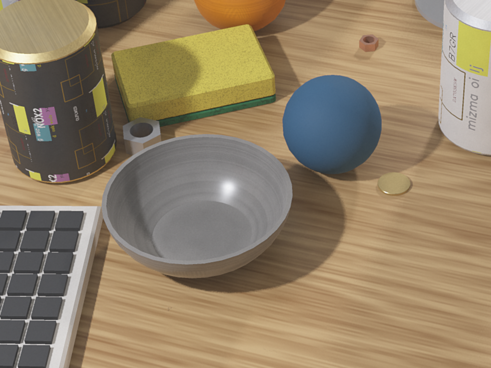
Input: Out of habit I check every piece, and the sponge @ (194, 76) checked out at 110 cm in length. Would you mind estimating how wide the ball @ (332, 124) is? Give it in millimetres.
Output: approximately 65 millimetres
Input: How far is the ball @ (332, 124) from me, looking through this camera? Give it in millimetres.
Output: approximately 801 millimetres
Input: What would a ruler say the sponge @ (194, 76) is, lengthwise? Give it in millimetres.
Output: I think there's been a mix-up: it looks like 110 millimetres, not 110 cm.
